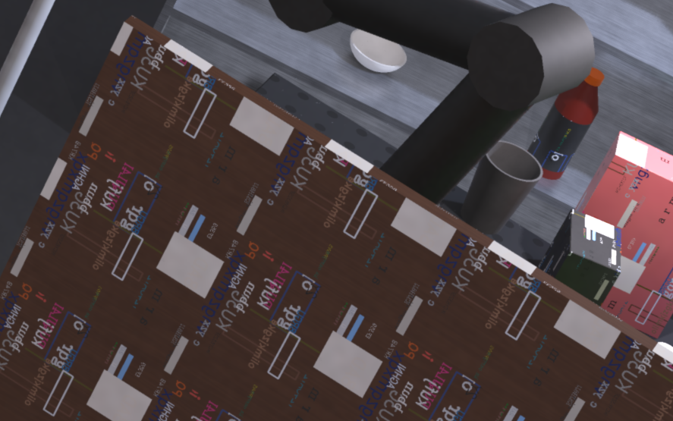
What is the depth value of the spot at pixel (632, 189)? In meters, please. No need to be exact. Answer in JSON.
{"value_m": 4.8}
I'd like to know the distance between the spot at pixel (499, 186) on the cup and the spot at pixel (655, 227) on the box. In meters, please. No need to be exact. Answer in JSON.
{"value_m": 0.2}
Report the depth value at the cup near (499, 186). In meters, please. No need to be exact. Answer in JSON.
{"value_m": 4.9}
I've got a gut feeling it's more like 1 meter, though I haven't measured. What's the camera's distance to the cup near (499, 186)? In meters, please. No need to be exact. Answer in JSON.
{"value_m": 4.9}
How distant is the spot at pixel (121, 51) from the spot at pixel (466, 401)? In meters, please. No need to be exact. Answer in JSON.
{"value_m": 0.5}
